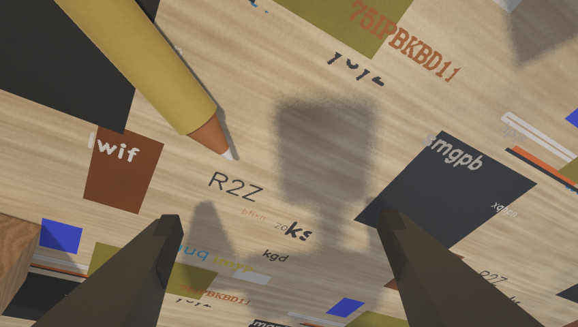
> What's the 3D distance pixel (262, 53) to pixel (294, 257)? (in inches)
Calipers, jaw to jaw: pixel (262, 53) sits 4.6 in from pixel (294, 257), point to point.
No need to estimate: it's 4.6 in.
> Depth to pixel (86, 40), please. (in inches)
3.9 in.
